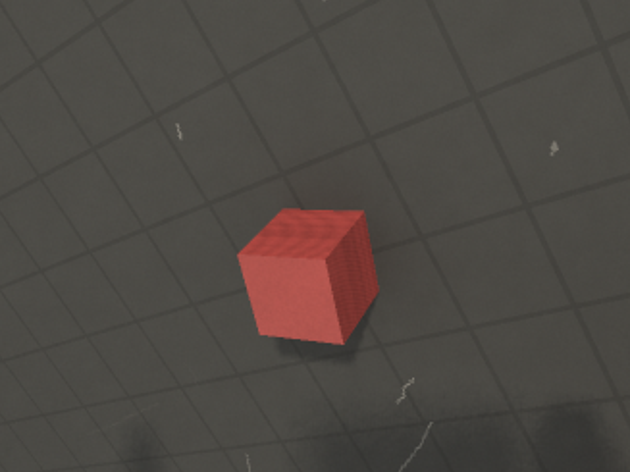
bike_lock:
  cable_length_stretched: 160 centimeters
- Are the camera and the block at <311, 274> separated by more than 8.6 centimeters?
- Yes.
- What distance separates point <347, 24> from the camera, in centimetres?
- Approx. 14.1 centimeters.
